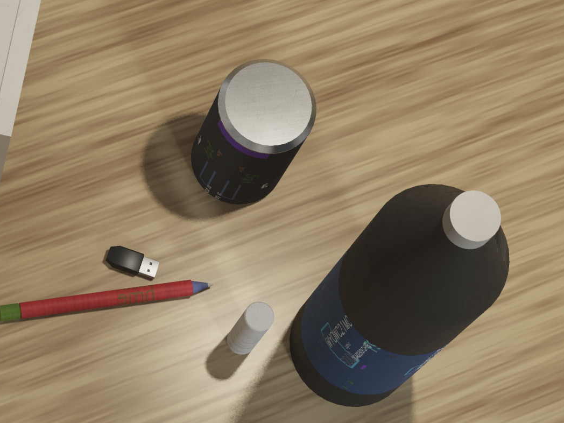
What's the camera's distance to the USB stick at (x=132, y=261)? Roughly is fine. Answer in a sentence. Measured from the camera, the USB stick at (x=132, y=261) is 1.5 m away.
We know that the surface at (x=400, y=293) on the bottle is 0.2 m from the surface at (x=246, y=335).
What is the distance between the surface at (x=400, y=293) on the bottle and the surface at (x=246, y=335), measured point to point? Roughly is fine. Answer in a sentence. A string stretched from the surface at (x=400, y=293) on the bottle to the surface at (x=246, y=335) would measure 0.2 m.
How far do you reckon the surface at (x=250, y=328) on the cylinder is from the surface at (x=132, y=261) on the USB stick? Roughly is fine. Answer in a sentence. The straight-line distance between the surface at (x=250, y=328) on the cylinder and the surface at (x=132, y=261) on the USB stick is 0.1 m.
